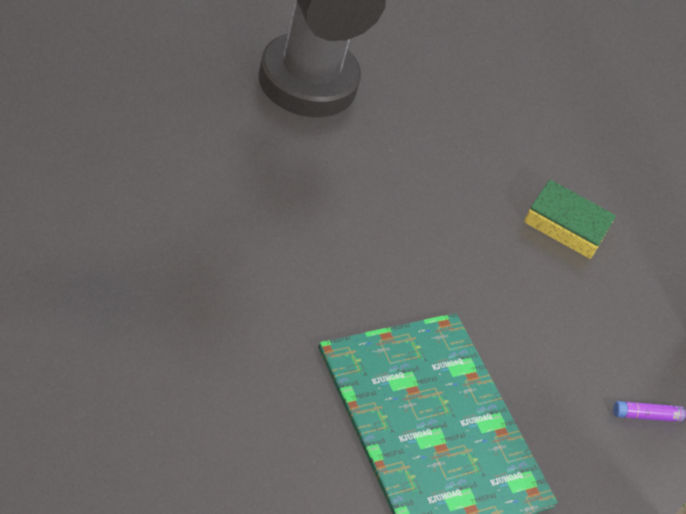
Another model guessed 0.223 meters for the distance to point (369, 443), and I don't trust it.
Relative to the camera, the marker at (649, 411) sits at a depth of 1.29 meters.
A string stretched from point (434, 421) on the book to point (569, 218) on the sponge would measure 0.343 meters.
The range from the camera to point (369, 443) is 1.2 meters.
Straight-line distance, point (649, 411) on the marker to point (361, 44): 0.629 meters.
